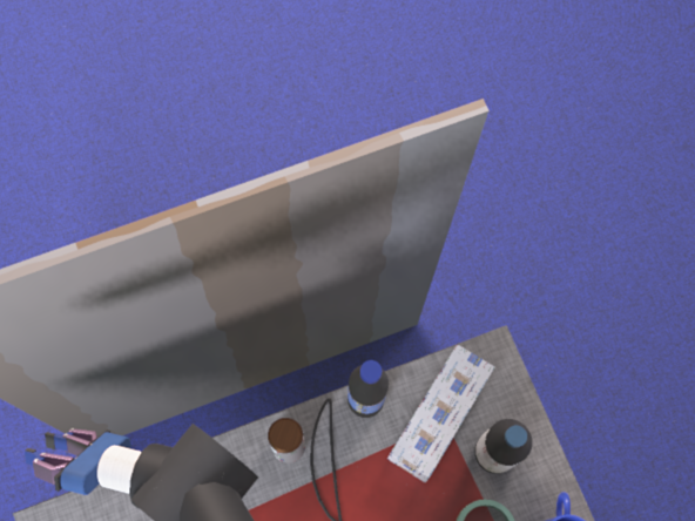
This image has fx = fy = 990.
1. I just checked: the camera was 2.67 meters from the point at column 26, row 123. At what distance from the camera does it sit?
2.67 meters.
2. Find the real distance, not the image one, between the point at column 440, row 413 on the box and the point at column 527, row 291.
1.08 meters.
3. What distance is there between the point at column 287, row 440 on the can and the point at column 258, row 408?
1.01 meters.
